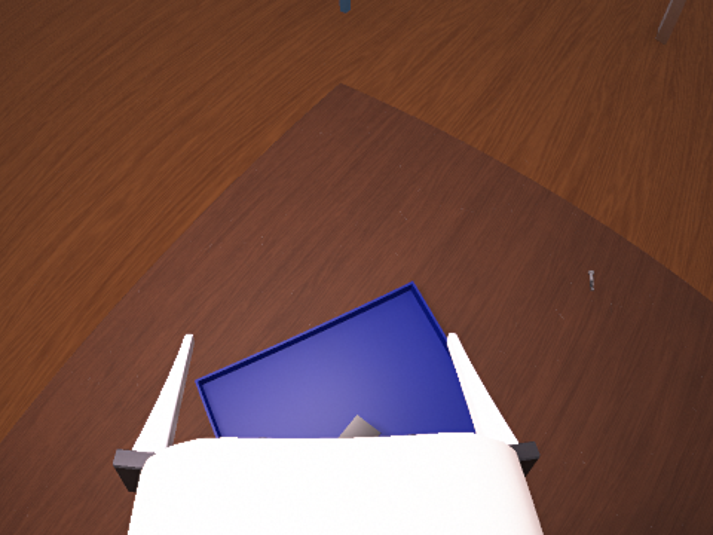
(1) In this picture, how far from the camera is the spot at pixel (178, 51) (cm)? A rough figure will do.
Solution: 170cm.
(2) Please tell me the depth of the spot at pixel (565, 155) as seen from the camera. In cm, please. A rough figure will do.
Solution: 142cm.
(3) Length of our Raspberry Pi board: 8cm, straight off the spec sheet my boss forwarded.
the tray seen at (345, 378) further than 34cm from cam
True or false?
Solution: True.
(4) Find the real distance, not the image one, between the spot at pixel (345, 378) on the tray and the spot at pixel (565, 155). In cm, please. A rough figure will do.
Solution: 128cm.
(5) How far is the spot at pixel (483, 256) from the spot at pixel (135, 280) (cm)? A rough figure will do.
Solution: 103cm.
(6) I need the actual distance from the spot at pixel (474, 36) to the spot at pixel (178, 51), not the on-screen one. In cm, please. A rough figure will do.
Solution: 125cm.
